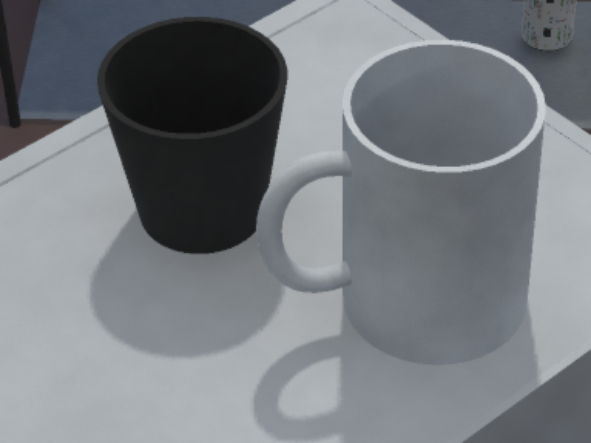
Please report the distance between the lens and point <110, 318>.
Roughly 808 mm
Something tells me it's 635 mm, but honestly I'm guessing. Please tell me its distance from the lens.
Roughly 808 mm
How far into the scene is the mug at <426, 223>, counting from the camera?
Roughly 732 mm
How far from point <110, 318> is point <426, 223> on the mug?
Roughly 152 mm
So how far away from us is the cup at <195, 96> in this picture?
Roughly 848 mm
